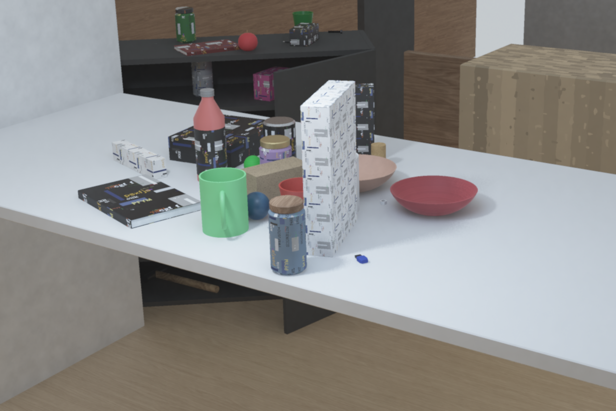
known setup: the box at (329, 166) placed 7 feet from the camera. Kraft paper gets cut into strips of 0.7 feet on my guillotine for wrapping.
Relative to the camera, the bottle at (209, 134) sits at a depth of 8.6 feet.
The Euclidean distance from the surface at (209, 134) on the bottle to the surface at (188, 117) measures 2.2 feet.
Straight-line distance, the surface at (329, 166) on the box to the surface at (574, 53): 6.2 feet.
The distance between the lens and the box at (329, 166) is 7 feet.
